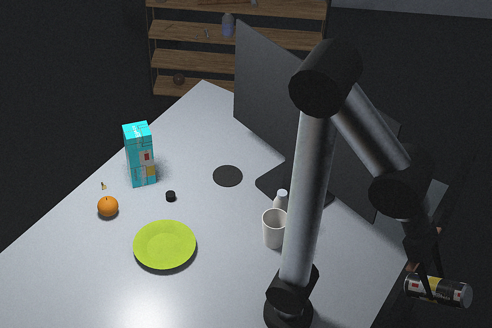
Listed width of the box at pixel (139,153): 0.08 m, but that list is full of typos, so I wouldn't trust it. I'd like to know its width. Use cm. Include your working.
Distance: about 186.0 cm
Edge pixels: (126, 156), (153, 152)
Apparent span = sqrt((153 - 126)^2 + (156 - 152)^2) = 27 px
Focal length: about 620 px
Real span = distance * apparent span / focal length = 186.0 * 27 / 620 = 8.1 cm
